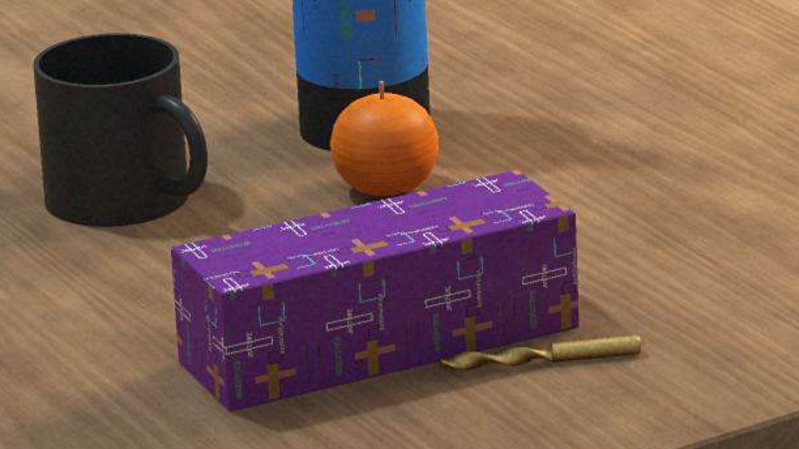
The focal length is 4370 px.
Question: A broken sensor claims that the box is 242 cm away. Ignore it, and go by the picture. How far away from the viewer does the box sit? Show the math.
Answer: Actual size ≈ 20.9 cm
Endpoints: (178, 334), (576, 245)
Size in the image = √((576 - 178)² + (334 - 245)²) = 408 px
Distance = focal length · actual size / size in the image = 4370 · 20.9 / 408 = 223.9 cm
